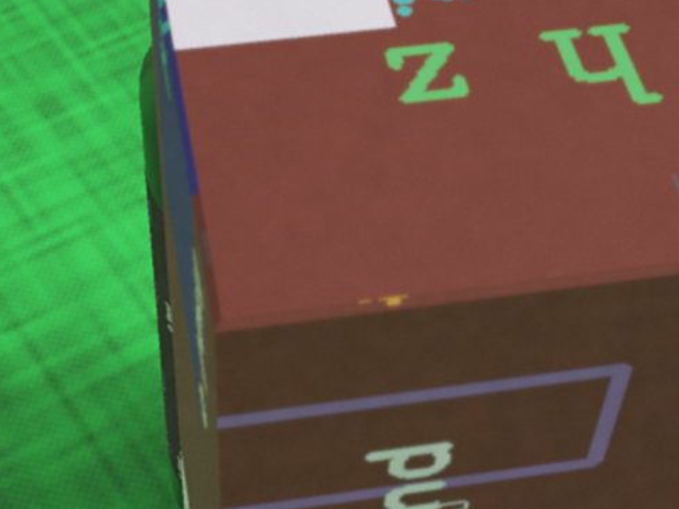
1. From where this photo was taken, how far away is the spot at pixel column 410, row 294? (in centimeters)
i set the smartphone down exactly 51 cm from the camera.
13.5 centimeters.
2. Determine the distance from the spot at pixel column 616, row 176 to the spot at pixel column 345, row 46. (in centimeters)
3.1 centimeters.
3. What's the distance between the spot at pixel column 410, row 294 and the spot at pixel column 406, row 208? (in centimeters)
1 centimeter.
